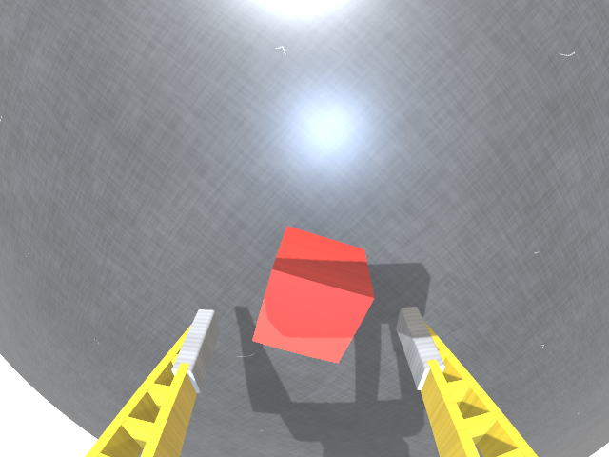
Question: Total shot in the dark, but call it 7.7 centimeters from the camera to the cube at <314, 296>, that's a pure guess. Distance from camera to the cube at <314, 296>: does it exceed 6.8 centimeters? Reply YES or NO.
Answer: YES.

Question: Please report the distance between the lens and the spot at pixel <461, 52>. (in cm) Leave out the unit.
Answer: 9.3

